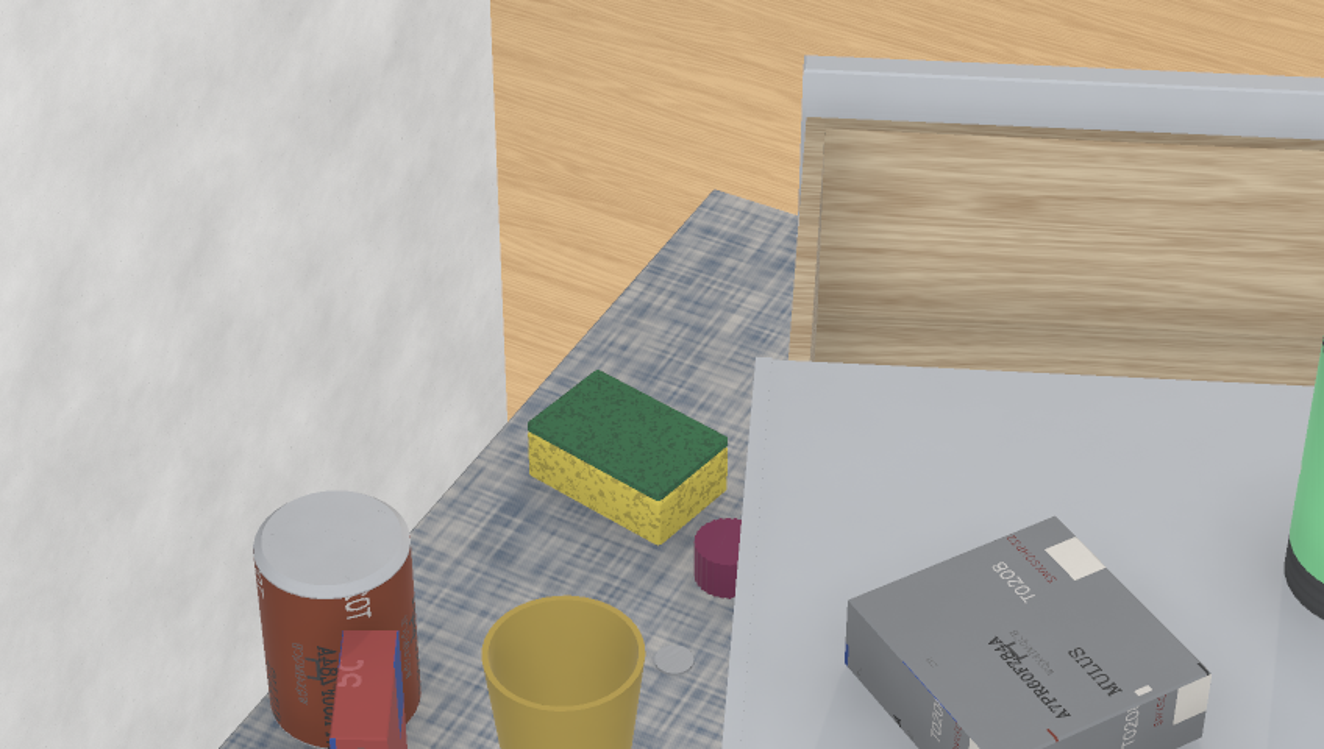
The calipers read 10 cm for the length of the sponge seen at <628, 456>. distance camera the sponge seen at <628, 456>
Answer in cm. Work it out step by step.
True size ≈ 10.0 cm (given)
Opposite edges: (545, 410), (711, 501)
Apparent size = √((711 − 545)² + (501 − 410)²) = 189 px
Focal length ≈ 3130 px
Depth = focal length × true size ÷ apparent size = 3130 × 10.0 ÷ 189 = 165.6 cm
